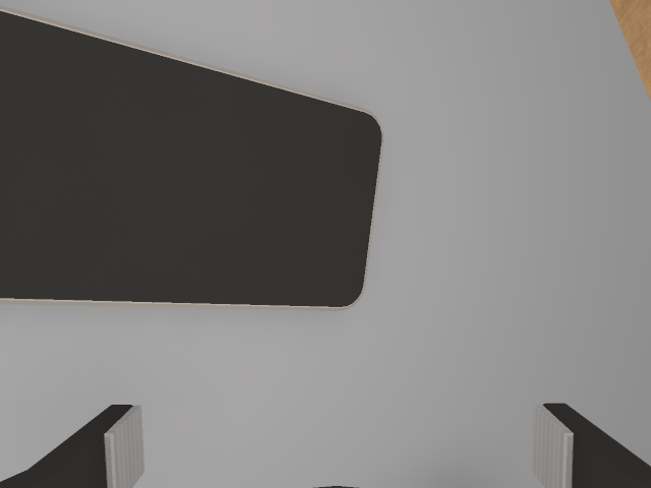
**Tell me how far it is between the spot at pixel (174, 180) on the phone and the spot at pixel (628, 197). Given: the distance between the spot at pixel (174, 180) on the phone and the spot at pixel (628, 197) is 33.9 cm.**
33.9 cm

